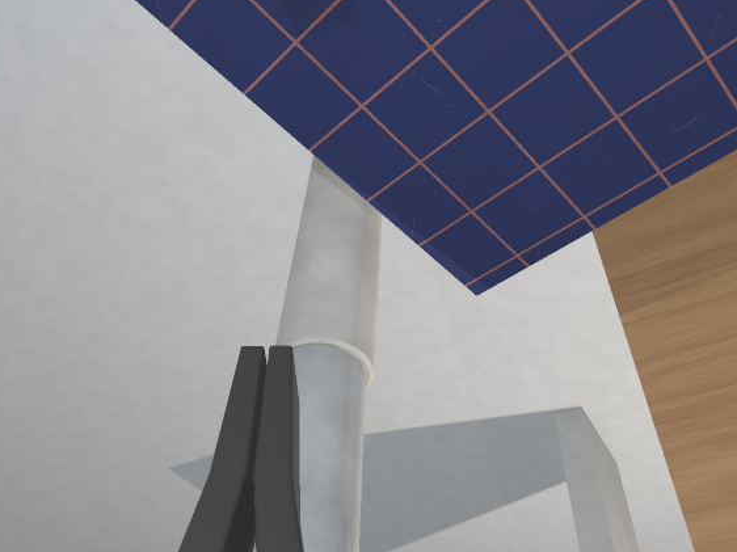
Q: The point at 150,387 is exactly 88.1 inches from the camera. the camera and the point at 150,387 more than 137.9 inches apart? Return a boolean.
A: False
